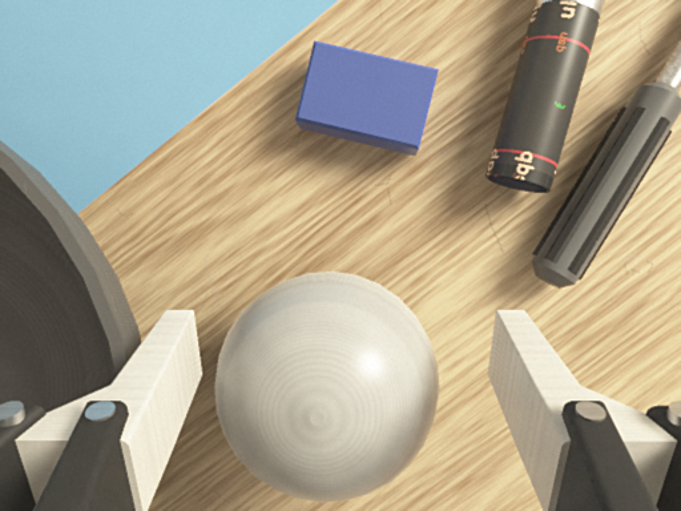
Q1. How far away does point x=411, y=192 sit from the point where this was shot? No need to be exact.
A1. 16 centimeters.

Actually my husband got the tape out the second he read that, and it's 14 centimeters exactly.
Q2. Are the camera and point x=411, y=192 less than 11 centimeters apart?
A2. No.

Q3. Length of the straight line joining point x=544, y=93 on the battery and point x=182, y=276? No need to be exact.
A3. 10 centimeters.

